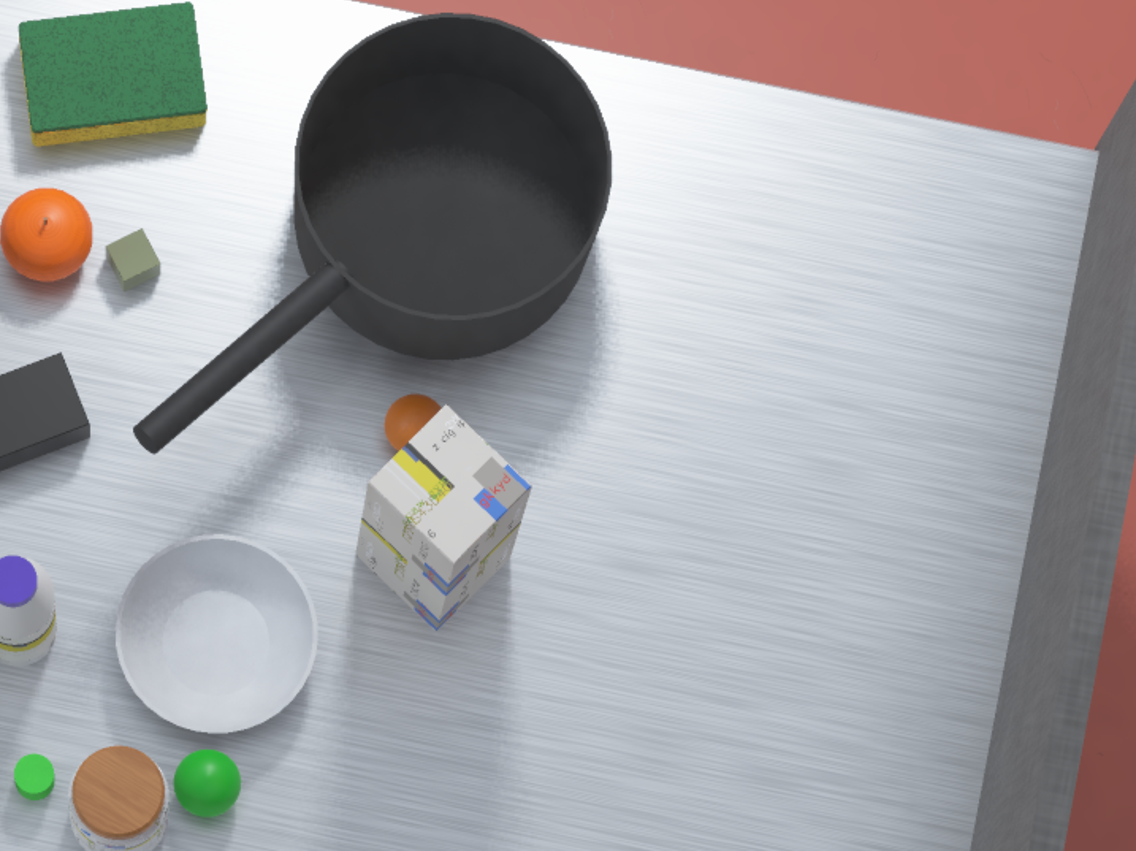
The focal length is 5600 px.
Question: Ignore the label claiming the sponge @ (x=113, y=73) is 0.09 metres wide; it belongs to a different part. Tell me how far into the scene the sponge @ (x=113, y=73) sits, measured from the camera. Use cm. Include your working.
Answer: Actual size ~ 11.3 cm
Edges: (26, 84), (200, 63)
Apparent size = sqrt((200 - 26)**2 + (84 - 63)**2) = 175 px
Depth = focal length * actual size / apparent size = 5600 * 11.3 / 175 = 361.6 cm
